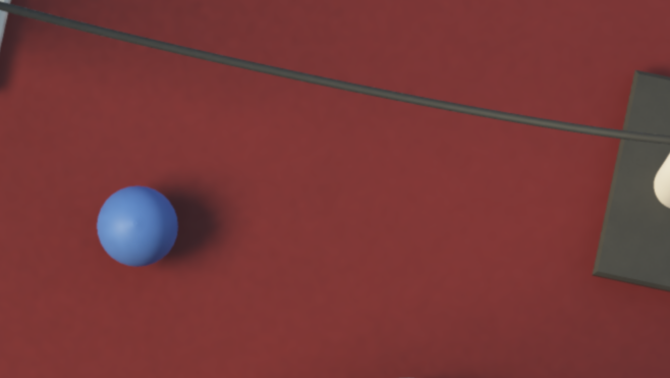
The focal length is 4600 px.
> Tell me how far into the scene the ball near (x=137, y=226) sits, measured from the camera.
Roughly 2.42 metres
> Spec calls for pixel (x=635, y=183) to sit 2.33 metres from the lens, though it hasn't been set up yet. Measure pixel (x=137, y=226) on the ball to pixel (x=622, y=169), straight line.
Roughly 0.26 metres
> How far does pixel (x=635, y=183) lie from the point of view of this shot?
Roughly 2.45 metres
